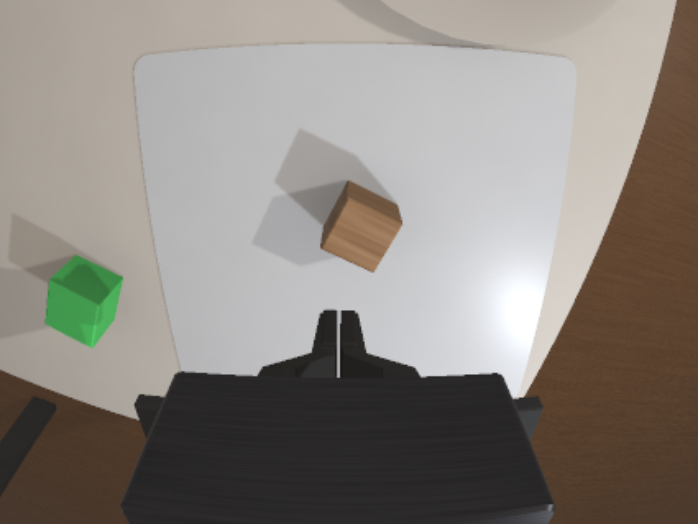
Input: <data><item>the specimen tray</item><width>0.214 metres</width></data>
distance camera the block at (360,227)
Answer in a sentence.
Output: In camera coordinates, the block at (360,227) has a depth of 0.264 metres.
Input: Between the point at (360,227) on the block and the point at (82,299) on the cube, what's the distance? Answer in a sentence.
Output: The vector from the point at (360,227) on the block to the point at (82,299) on the cube has a length of 0.198 metres.
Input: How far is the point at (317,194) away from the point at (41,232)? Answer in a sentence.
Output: Between the point at (317,194) and the point at (41,232), the distance is 0.224 metres.
